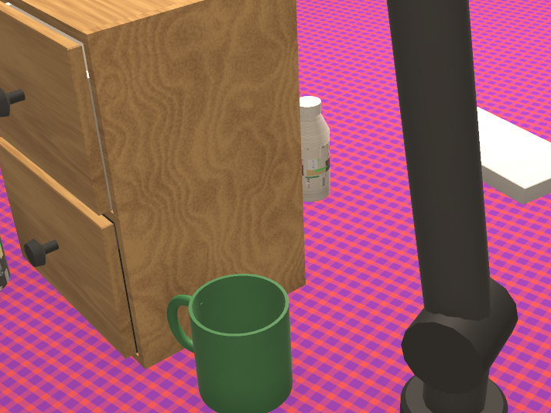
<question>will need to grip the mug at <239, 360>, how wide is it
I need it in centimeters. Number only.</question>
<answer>8.9</answer>
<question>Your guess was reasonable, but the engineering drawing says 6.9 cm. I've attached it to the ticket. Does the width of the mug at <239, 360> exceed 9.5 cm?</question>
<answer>no</answer>
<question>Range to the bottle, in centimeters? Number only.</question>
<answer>77.3</answer>
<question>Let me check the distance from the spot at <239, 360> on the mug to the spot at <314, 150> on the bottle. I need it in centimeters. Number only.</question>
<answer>28</answer>
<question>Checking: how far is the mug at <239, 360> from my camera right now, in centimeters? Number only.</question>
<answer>54.8</answer>
